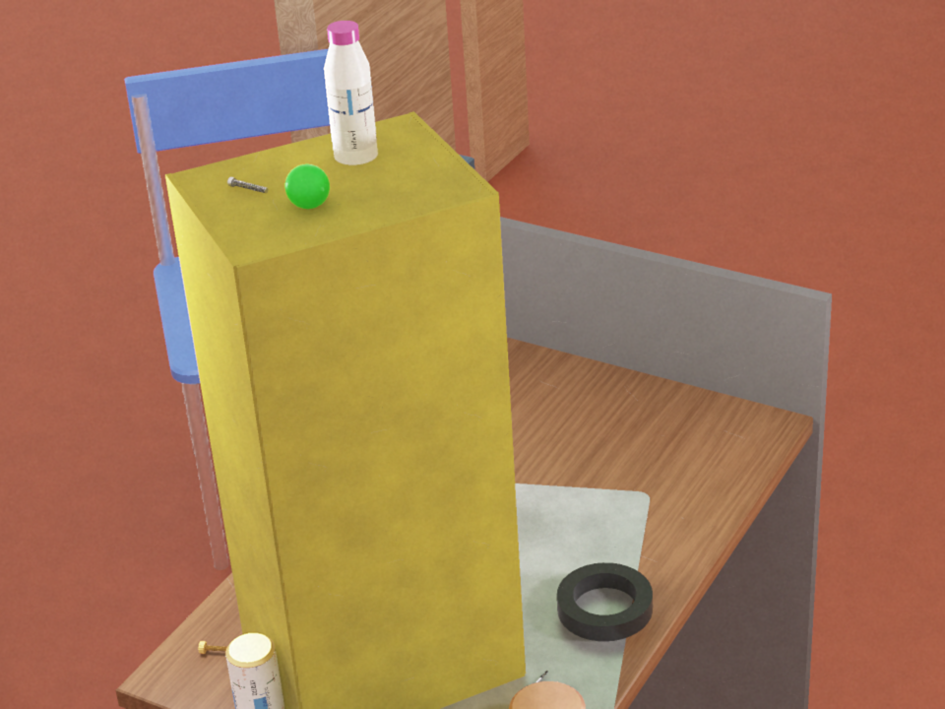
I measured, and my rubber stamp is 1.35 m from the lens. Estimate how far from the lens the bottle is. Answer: 1.84 m.
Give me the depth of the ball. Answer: The ball sits about 1.79 m away.
